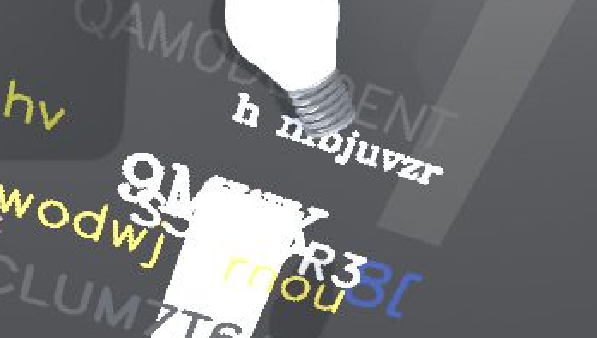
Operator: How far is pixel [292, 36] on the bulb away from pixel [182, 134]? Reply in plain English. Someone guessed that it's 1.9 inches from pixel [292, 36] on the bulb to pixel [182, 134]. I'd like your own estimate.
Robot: The direct distance between pixel [292, 36] on the bulb and pixel [182, 134] works out to 1.8 inches.
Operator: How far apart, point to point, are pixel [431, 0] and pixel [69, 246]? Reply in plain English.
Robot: The segment joining pixel [431, 0] and pixel [69, 246] has a length of 4.2 inches.
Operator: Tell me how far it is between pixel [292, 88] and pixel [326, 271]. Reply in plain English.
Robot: The direct distance between pixel [292, 88] and pixel [326, 271] works out to 2.3 inches.
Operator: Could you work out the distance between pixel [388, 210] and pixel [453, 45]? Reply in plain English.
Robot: Straight-line distance, pixel [388, 210] to pixel [453, 45]: 1.7 inches.
